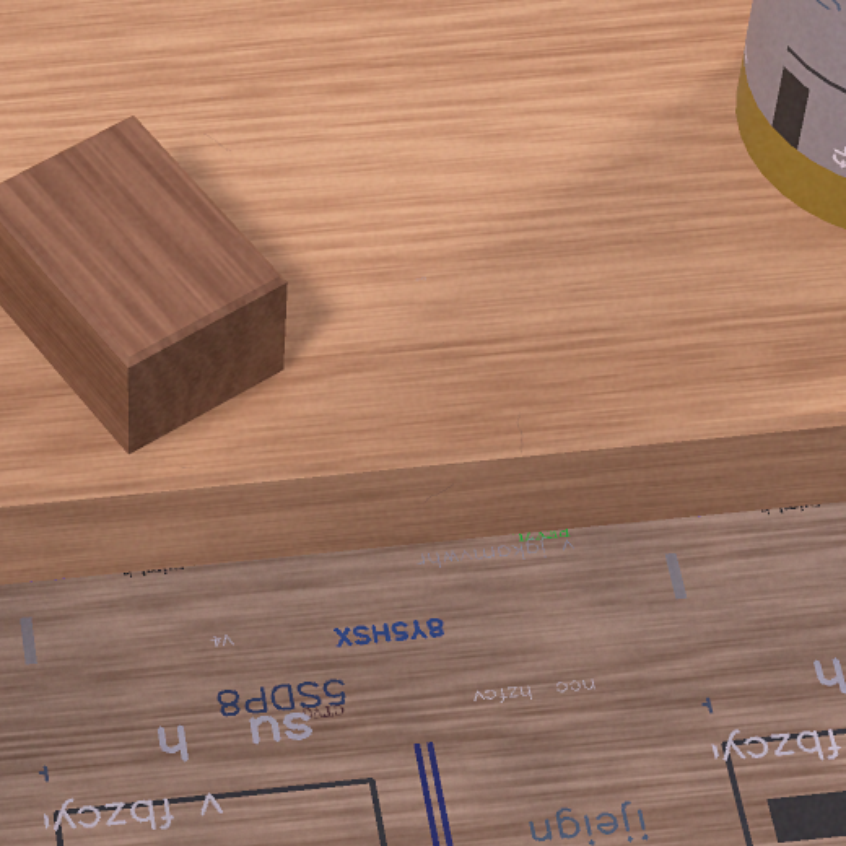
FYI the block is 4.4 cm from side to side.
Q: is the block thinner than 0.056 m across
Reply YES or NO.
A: YES
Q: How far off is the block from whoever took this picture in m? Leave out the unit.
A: 0.54
